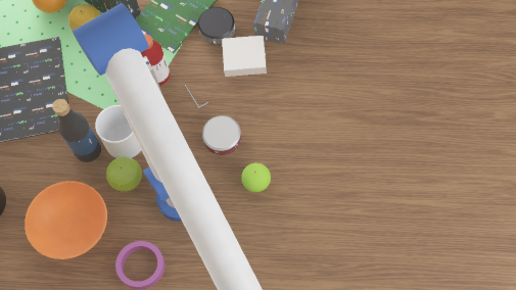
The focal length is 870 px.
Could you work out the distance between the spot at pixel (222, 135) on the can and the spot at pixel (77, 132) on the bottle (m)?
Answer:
About 0.31 metres
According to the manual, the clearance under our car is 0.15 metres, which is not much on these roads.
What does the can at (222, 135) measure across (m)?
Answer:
About 0.08 metres
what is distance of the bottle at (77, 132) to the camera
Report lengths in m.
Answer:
About 1.8 metres
